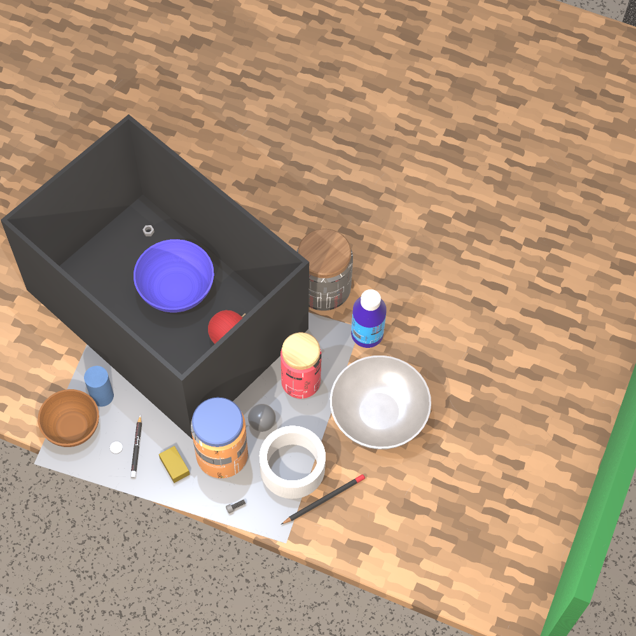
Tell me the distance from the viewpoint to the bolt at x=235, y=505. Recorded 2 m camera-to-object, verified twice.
2 m
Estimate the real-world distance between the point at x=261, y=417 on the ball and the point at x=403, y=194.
0.47 m
